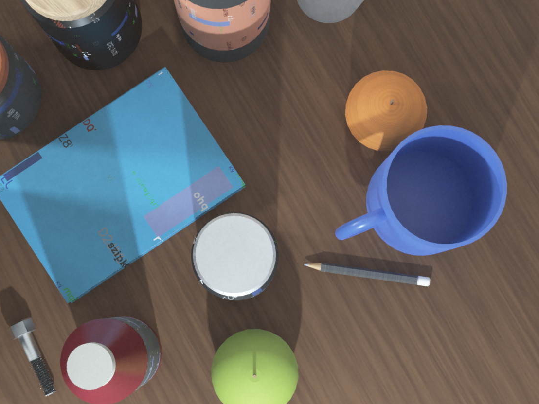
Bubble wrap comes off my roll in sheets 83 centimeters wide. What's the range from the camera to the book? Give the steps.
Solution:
Physical size ≈ 17.4 cm
Endpoints: (29, 244), (205, 126)
Apparent size = √((205 − 29)² + (244 − 126)²) = 212 px
Focal length ≈ 970 px
Depth = focal length × physical size ÷ apparent size = 970 × 17.4 ÷ 212 = 79.6 cm
